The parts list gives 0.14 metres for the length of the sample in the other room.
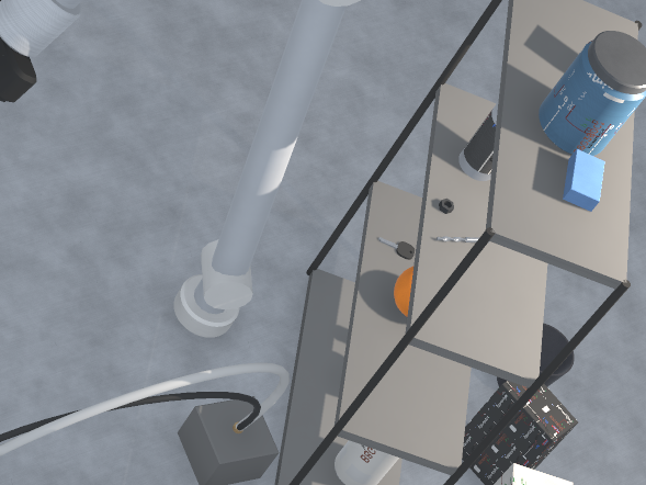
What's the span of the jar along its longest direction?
Maybe 0.15 metres.
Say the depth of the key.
That's 2.86 metres.
